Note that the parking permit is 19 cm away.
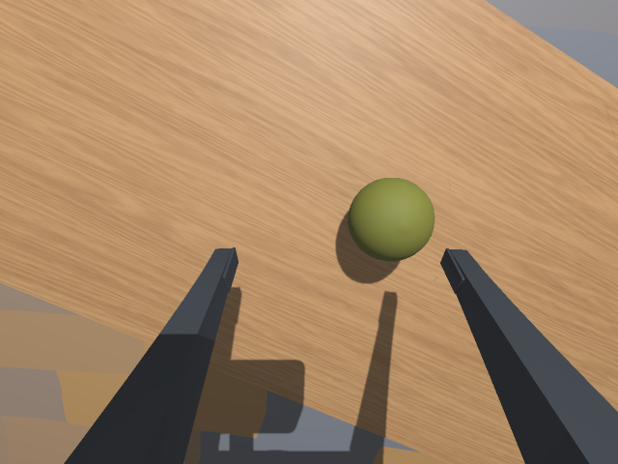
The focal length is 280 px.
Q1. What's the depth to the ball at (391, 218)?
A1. About 12.5 cm from the camera.

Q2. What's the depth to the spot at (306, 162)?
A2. Roughly 15.9 cm from the viewpoint.

